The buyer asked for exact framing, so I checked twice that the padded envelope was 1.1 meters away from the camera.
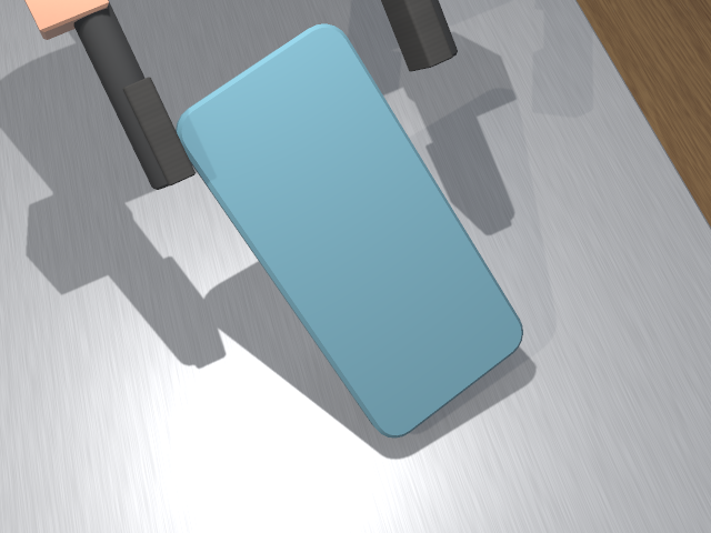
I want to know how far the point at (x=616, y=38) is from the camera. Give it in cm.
136.6 cm
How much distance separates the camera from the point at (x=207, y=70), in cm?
47.7 cm
